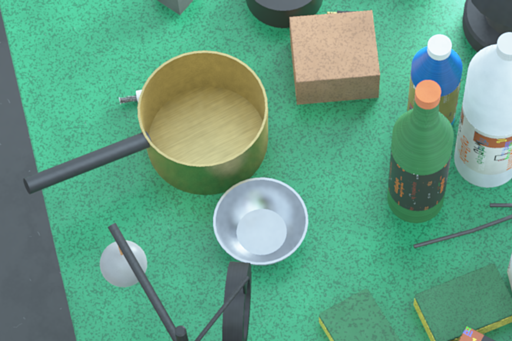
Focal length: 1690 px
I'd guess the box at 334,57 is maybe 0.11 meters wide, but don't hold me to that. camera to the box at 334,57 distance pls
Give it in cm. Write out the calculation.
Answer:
Physical span ~ 11.4 cm
Endpoints: (292, 60), (377, 53)
Apparent span = sqrt((377 - 292)**2 + (60 - 53)**2) = 85 px
Depth = focal length * physical span / apparent span = 1690 * 11.4 / 85 = 226.7 cm
